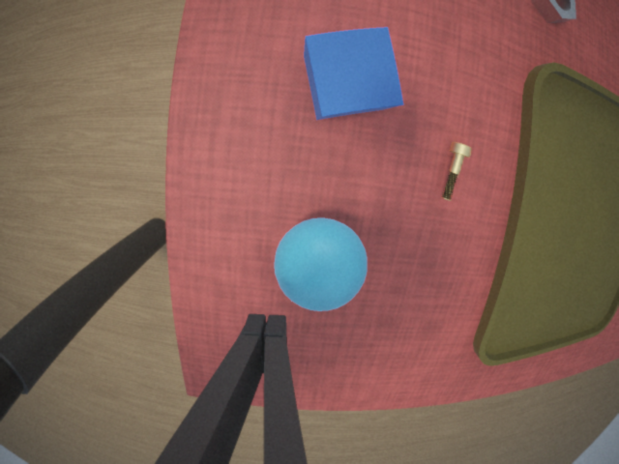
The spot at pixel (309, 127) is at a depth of 181 mm.
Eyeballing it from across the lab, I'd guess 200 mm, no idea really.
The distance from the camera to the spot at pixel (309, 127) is 181 mm.
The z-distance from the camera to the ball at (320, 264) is 153 mm.
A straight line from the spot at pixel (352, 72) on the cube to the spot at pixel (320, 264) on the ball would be 99 mm long.
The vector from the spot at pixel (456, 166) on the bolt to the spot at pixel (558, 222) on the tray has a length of 138 mm.
